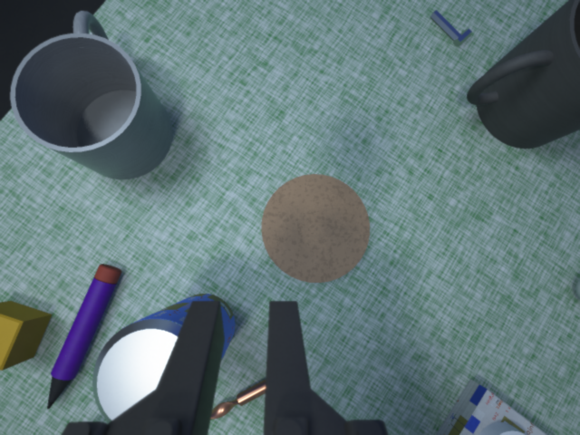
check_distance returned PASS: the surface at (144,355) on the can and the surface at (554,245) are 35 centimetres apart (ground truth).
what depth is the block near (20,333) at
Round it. 24 centimetres
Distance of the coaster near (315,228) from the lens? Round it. 30 centimetres
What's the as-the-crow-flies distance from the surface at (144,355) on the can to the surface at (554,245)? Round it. 35 centimetres
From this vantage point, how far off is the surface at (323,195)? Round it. 30 centimetres
